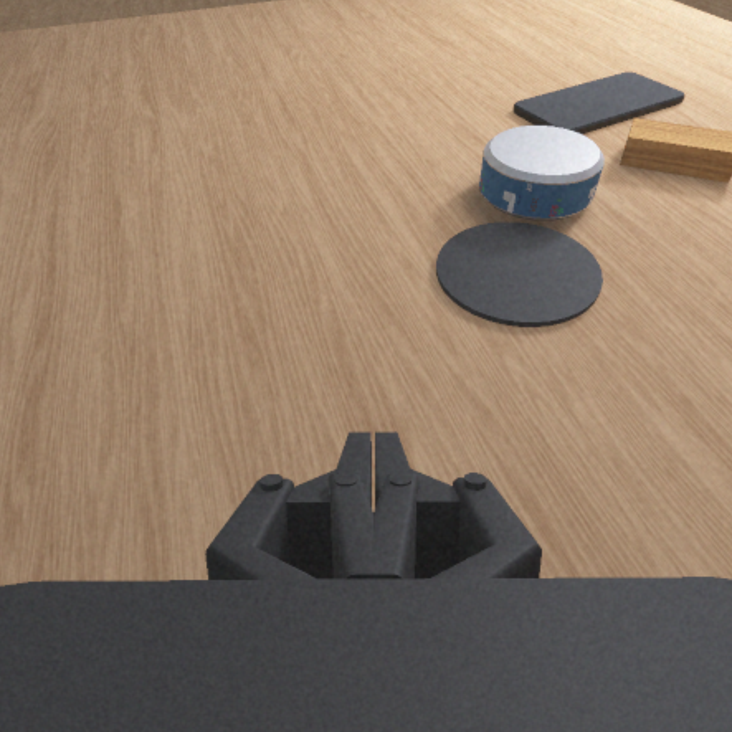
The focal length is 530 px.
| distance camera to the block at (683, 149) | 15.8 inches |
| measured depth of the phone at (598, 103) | 19.4 inches |
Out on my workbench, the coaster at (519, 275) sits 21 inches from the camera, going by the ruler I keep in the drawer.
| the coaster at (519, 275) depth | 21 inches |
